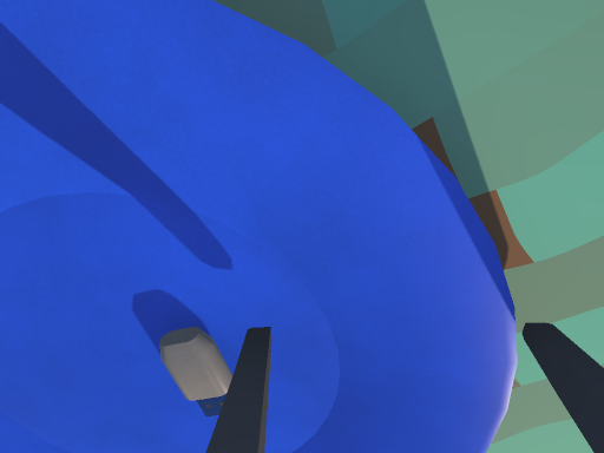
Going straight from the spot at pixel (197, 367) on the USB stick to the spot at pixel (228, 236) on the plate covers 1.8 inches.
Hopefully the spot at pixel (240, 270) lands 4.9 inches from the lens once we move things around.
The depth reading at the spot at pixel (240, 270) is 4.5 inches.
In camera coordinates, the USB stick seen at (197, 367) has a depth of 4.8 inches.
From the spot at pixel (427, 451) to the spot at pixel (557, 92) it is 4.8 inches.
